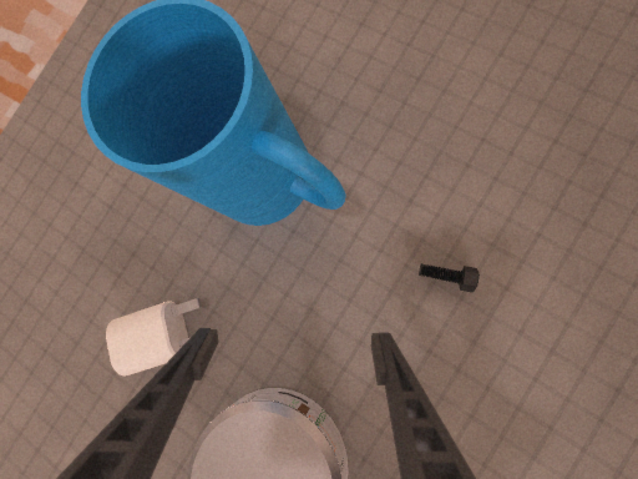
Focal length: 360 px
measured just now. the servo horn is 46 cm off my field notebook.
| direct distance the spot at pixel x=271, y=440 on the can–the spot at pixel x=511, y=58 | 27 cm |
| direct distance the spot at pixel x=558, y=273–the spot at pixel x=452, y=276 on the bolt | 6 cm |
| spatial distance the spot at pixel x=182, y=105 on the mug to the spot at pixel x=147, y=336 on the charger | 14 cm |
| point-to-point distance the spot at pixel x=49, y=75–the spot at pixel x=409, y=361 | 35 cm |
